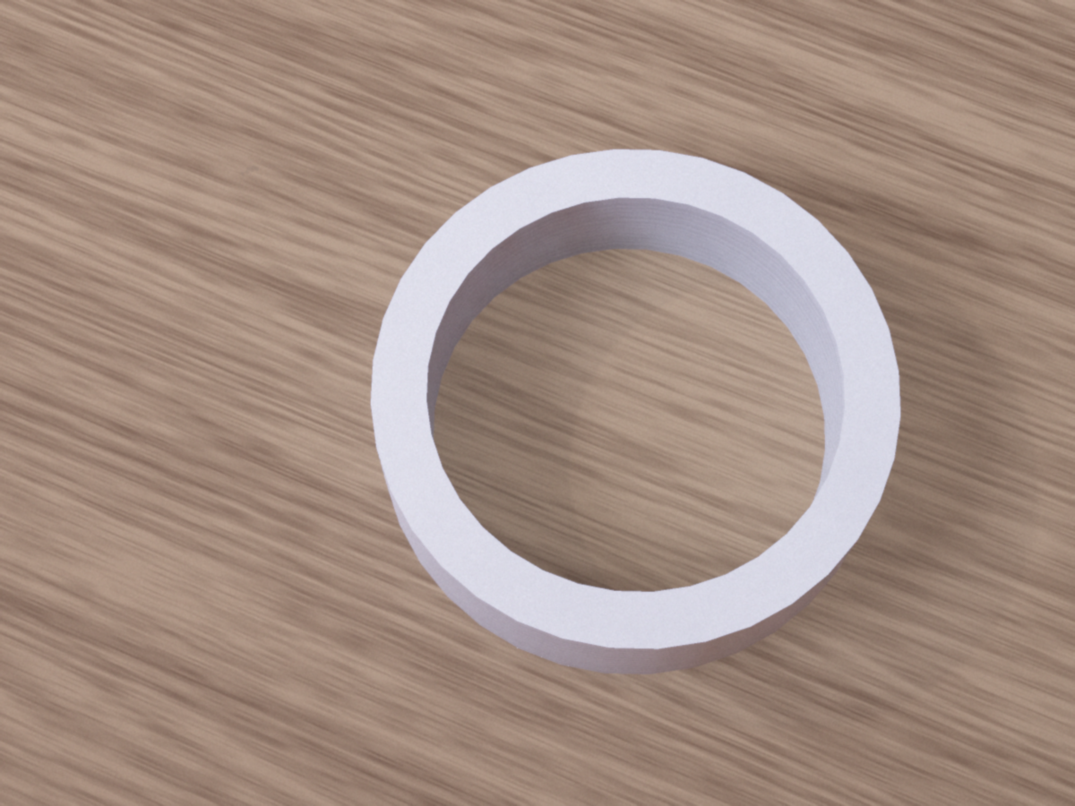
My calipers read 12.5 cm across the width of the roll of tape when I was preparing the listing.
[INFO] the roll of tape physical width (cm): 12.5
